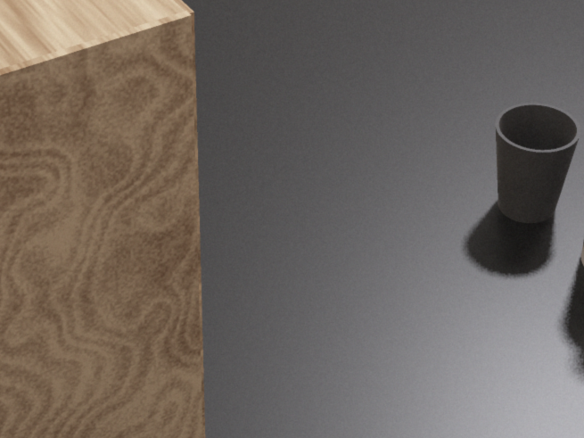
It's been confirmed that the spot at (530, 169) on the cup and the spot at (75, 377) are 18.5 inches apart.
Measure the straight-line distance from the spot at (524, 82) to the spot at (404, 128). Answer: 5.6 inches.
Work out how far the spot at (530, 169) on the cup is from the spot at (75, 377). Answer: 18.5 inches.
